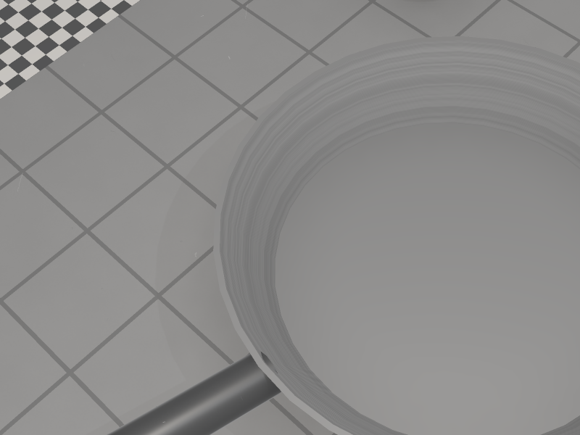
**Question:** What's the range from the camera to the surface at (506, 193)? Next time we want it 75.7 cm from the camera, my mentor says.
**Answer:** 49.3 cm

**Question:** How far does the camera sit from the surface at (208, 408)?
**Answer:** 38.7 cm

